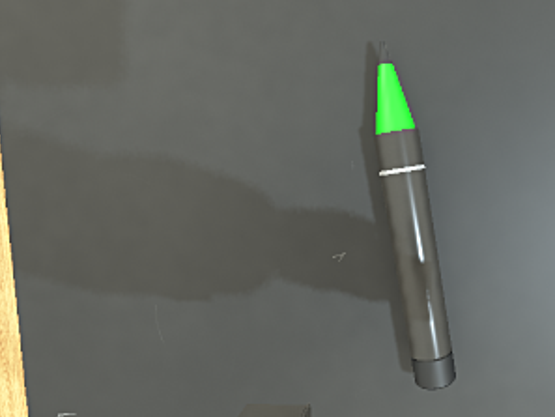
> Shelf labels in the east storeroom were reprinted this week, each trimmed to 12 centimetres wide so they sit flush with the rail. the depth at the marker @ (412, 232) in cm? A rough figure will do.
Looks like 17 centimetres.
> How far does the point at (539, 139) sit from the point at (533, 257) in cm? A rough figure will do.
I'd say 5 centimetres.
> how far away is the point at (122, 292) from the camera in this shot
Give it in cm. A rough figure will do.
The point at (122, 292) sits about 22 centimetres away.
